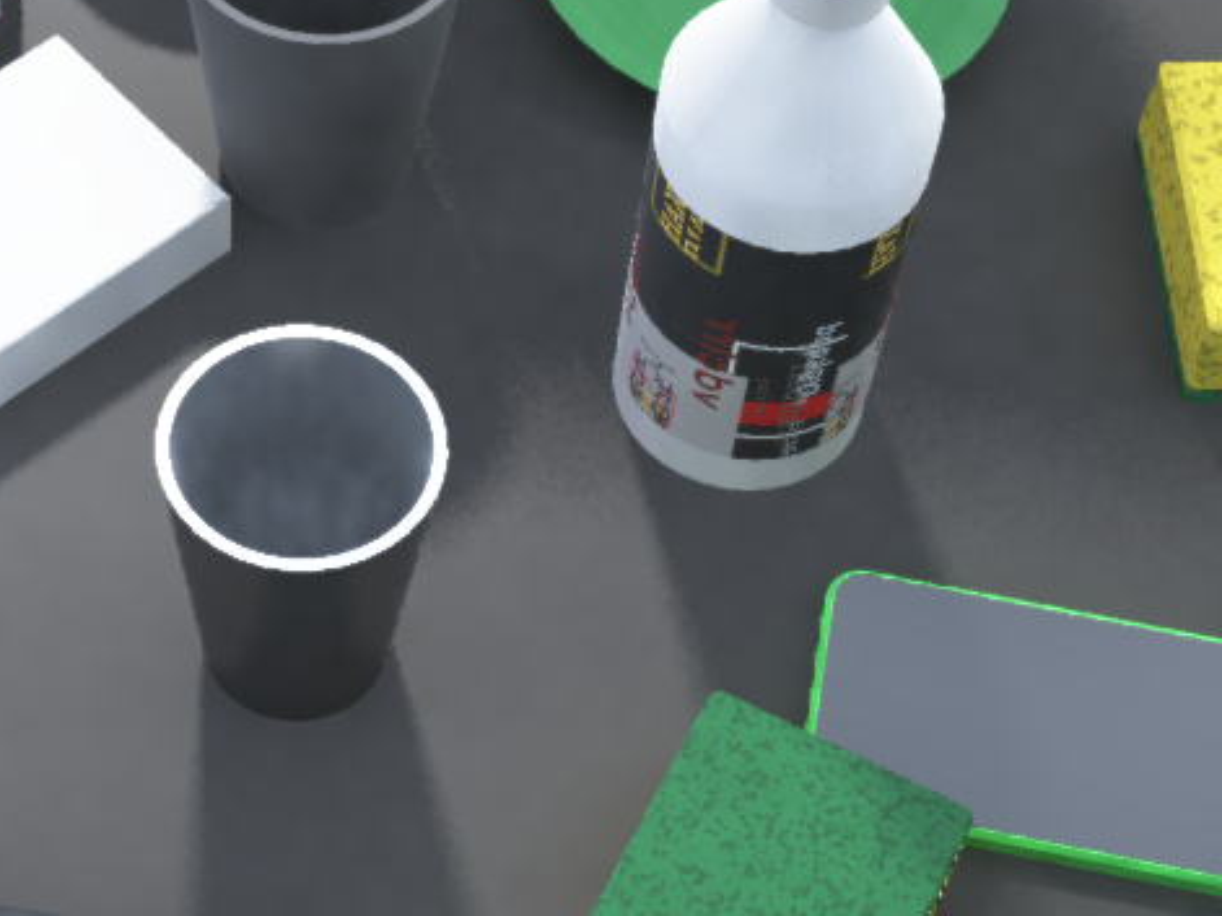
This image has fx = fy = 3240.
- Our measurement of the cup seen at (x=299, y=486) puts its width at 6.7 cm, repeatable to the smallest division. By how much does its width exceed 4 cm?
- 2.7 cm
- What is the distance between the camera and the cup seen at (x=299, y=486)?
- 87.5 cm
